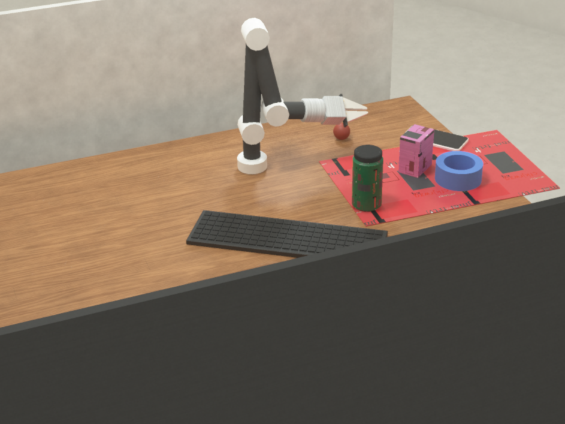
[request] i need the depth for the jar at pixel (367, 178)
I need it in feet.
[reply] 7.6 ft
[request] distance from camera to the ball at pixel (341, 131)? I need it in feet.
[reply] 8.7 ft
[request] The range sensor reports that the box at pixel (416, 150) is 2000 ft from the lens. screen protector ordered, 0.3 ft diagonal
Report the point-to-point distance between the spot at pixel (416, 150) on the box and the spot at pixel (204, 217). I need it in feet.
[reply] 1.8 ft
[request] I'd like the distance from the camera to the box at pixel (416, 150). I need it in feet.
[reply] That 2000 ft doesn't fit this picture. I'd estimate 8.1 ft.
